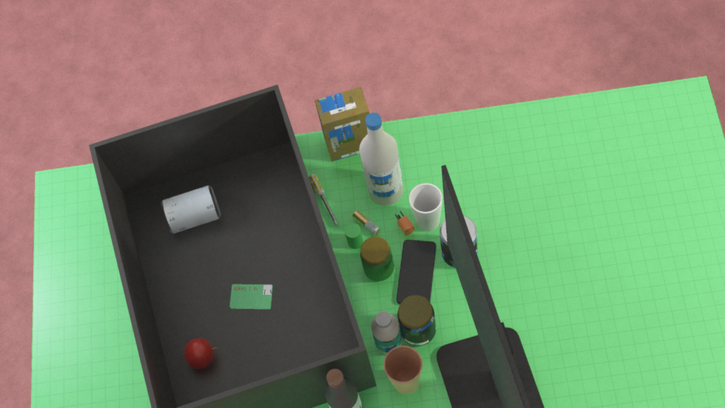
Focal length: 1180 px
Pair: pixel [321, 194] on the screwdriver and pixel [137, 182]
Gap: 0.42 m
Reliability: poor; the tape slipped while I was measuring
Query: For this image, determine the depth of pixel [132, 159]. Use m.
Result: 2.45 m
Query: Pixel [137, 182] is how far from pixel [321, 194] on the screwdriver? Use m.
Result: 0.4 m
